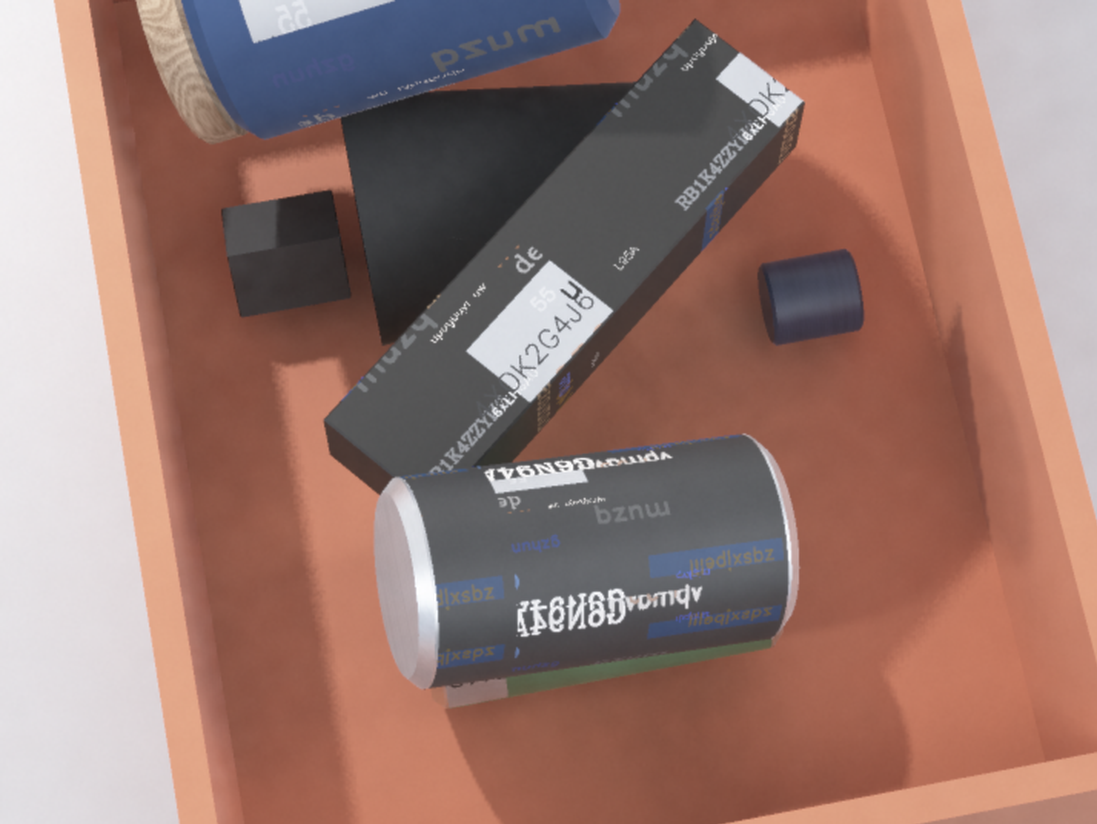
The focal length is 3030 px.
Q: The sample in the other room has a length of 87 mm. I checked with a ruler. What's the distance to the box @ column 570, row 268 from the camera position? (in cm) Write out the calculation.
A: Actual size ~ 19.2 cm
Endpoints: (372, 489), (761, 69)
Size in the image = sqrt((761 - 372)**2 + (489 - 69)**2) = 572 px
Distance = focal length * actual size / size in the image = 3030 * 19.2 / 572 = 101.7 cm
